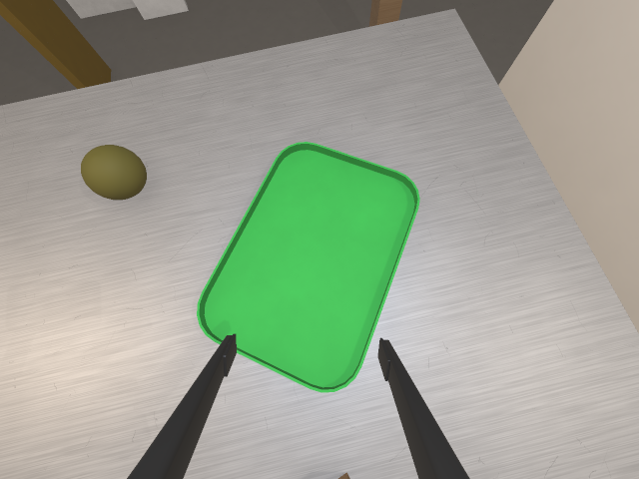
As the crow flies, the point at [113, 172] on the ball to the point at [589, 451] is 0.565 metres.
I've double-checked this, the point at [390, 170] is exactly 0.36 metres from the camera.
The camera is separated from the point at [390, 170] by 0.36 metres.
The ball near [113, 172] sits 0.33 metres from the camera.
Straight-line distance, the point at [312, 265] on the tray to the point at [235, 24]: 2.079 metres.
